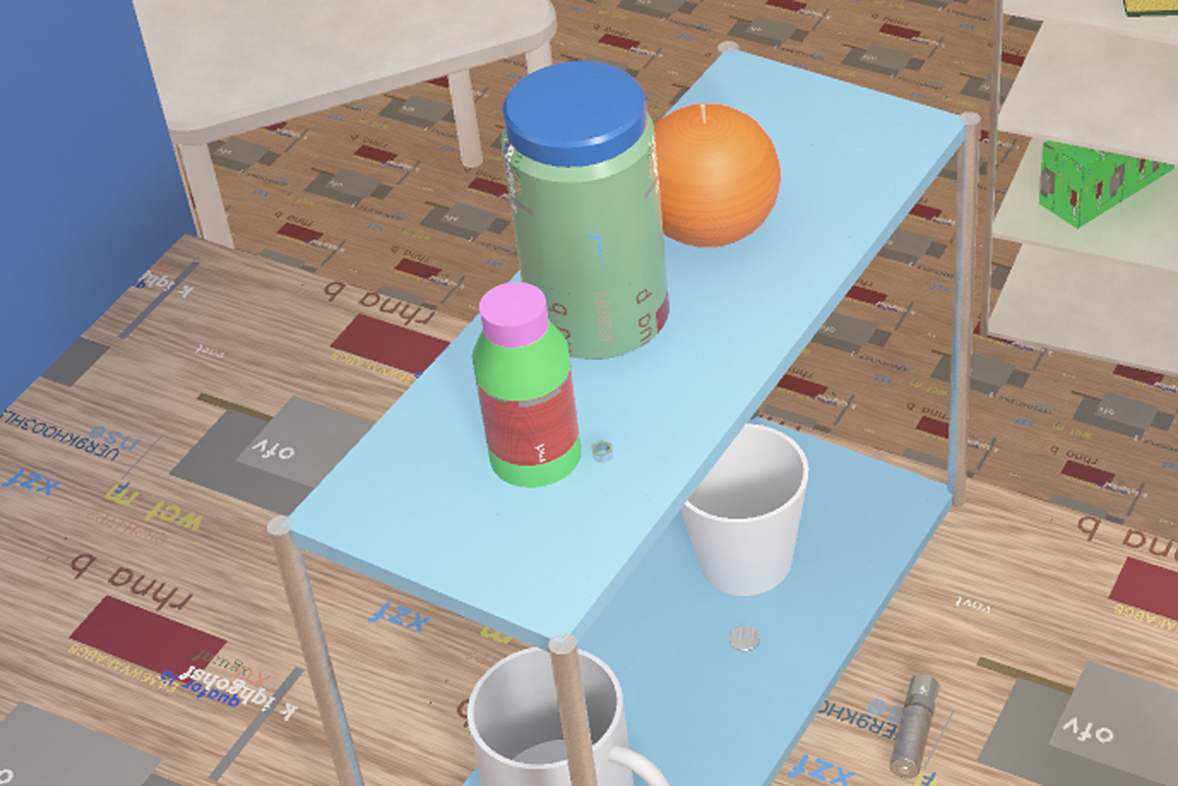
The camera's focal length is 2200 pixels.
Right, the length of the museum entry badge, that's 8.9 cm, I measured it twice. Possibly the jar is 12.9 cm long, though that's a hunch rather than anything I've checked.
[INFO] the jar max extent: 14.8 cm
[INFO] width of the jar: 7 cm
